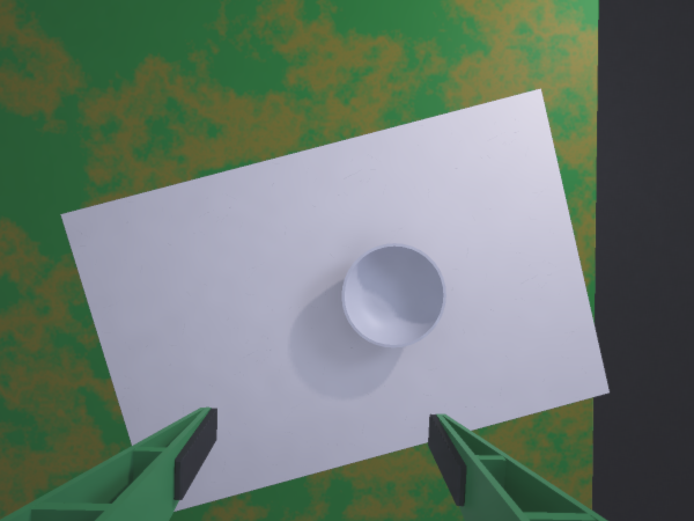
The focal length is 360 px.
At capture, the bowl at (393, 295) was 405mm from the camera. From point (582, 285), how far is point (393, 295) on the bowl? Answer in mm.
217mm
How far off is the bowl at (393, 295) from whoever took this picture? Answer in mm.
405mm
